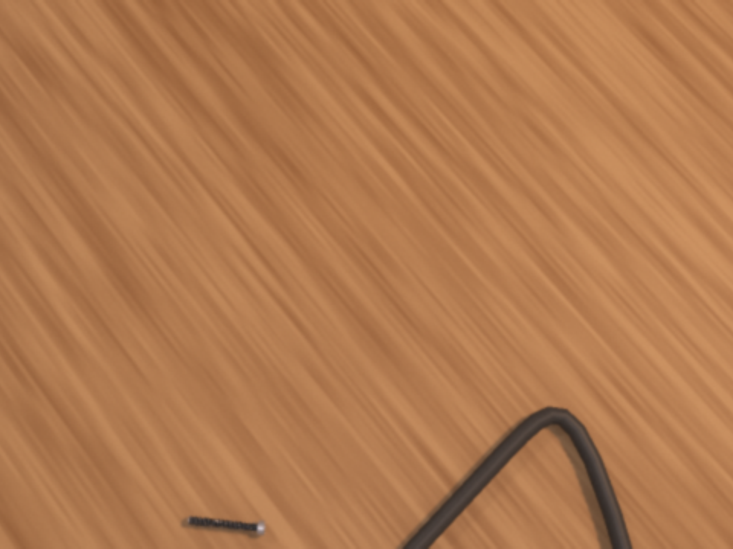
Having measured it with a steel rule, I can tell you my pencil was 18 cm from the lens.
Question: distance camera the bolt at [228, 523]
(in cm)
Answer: I'd estimate 26.4 cm.

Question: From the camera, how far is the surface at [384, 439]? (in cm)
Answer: Around 27.8 cm.

